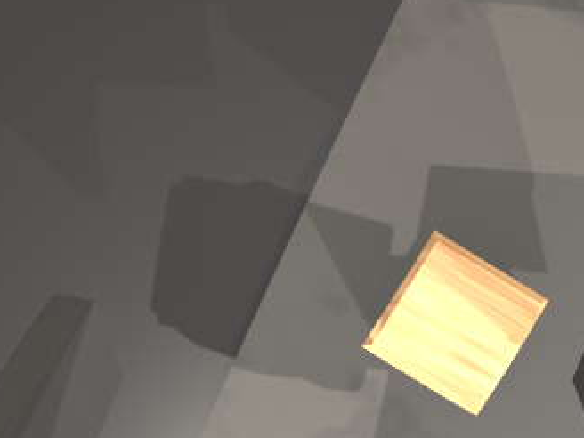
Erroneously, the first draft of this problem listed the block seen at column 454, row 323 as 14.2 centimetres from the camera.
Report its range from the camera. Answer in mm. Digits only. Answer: 81
